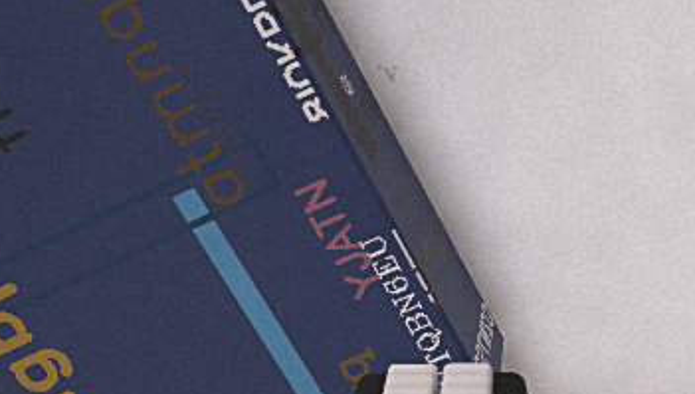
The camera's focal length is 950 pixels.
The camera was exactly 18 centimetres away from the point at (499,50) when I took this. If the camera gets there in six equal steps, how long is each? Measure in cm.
3 centimetres
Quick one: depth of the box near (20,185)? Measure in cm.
17.1 centimetres
